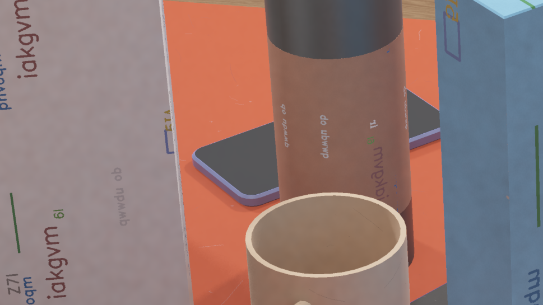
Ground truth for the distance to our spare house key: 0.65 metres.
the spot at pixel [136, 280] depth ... 1.36 metres
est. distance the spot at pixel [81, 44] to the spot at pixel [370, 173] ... 0.24 metres
